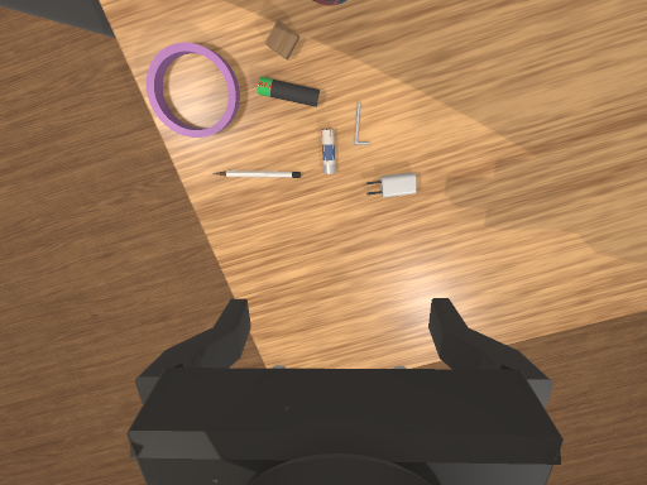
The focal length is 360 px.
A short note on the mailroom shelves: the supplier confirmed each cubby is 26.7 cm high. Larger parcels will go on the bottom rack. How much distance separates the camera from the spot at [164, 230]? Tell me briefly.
Its depth is about 133.4 cm.

